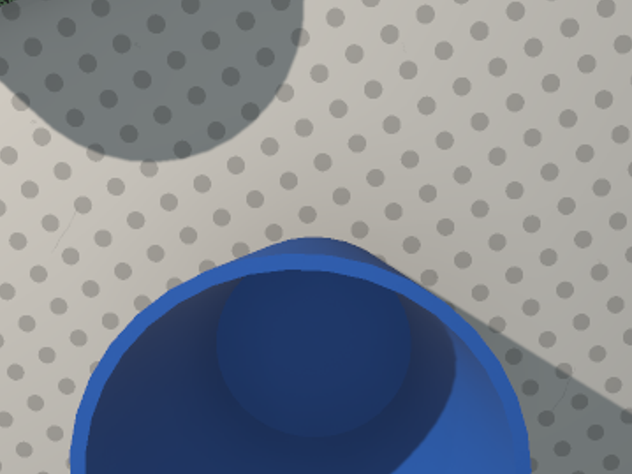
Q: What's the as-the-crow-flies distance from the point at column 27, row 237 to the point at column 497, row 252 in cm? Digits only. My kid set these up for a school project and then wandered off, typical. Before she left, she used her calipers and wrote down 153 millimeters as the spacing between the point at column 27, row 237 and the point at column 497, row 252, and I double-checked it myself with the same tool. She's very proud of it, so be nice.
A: 15.3
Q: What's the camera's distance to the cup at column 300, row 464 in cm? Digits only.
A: 27.8
